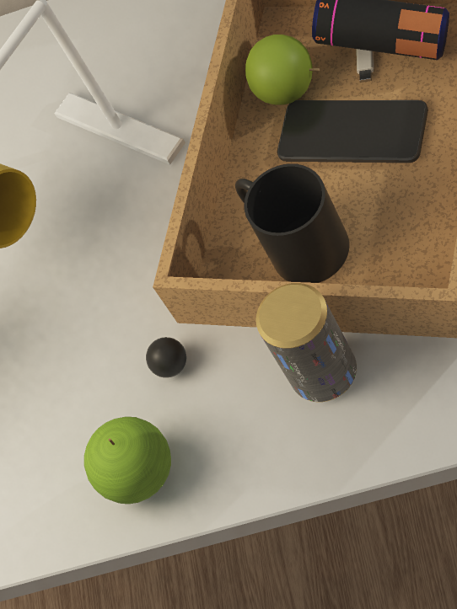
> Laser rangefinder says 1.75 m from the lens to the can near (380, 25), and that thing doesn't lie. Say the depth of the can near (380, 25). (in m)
1.75 m.
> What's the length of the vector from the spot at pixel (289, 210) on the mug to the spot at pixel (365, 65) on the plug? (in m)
0.19 m.
